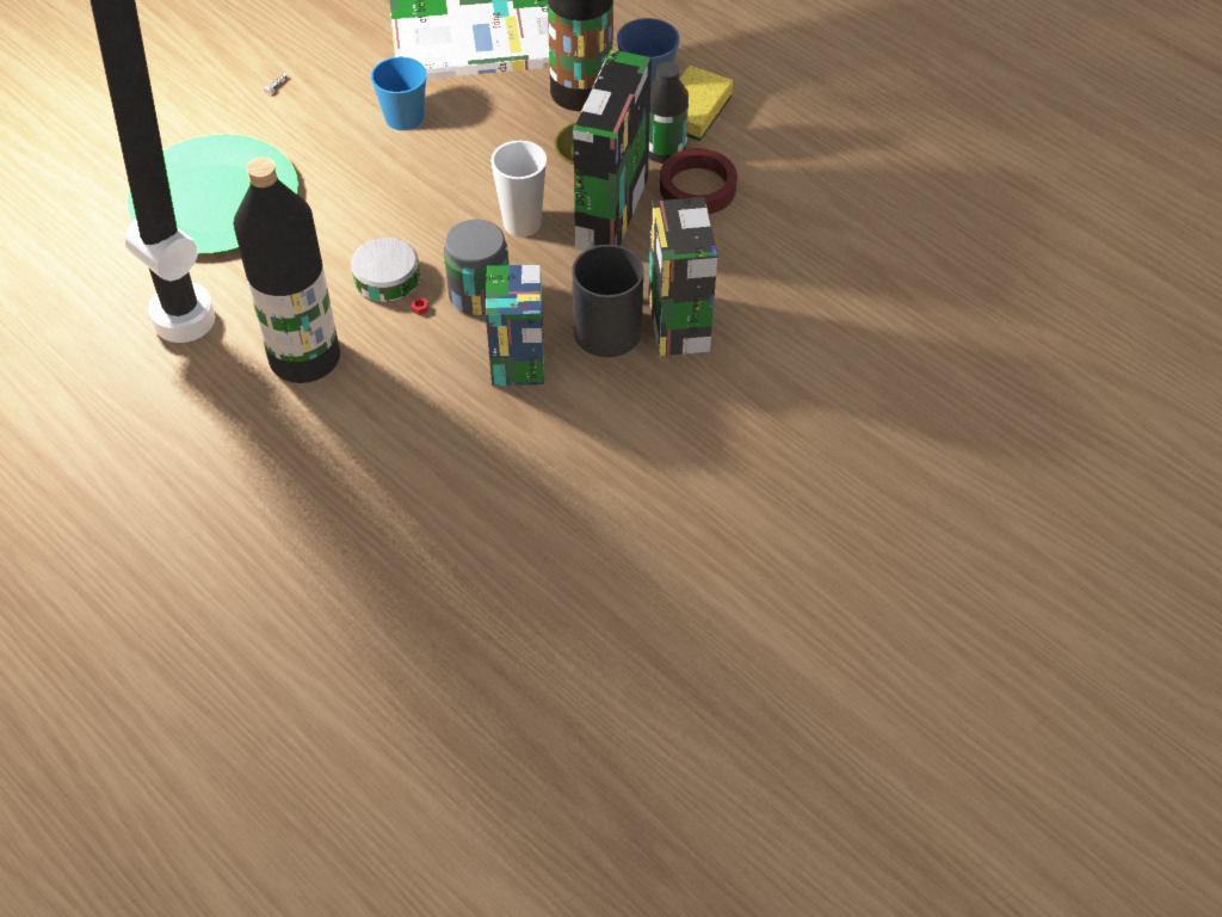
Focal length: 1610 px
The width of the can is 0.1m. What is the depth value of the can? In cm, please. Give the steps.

True size ≈ 10.0 cm (from the question)
Endpoints: (352, 269), (419, 269)
Apparent size = 419 - 352 = 67 px
Distance from the camera = focal length · true size / apparent size = 1610 · 10.0 / 67 = 240.3 cm
